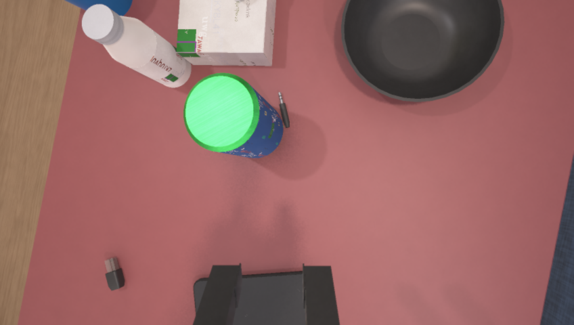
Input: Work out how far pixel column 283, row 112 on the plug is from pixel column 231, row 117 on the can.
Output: 12 cm
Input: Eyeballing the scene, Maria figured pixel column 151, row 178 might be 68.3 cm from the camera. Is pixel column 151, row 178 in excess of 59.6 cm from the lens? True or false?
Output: False
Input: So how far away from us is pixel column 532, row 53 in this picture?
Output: 34.9 cm
